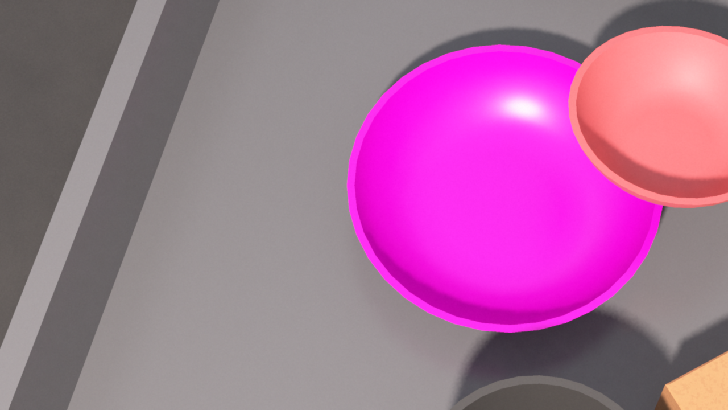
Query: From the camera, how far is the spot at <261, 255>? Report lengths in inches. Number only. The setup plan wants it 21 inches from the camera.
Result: 28.3
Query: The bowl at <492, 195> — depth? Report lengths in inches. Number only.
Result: 28.5
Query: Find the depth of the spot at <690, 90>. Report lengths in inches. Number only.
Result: 28
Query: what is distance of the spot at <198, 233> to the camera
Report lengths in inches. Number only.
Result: 28.5
